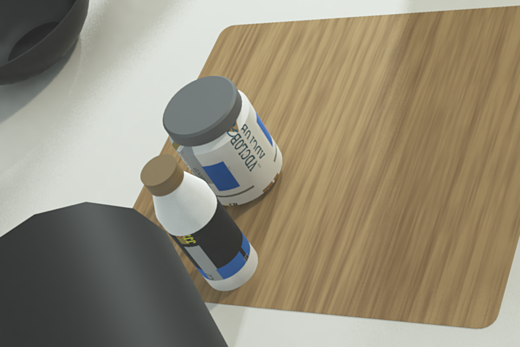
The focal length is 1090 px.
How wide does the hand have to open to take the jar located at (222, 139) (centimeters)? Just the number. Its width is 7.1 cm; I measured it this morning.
7.1

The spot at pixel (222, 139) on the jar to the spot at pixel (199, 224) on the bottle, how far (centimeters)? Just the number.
8.7

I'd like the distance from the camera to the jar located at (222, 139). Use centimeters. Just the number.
86.9

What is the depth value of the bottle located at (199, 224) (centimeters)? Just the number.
81.3

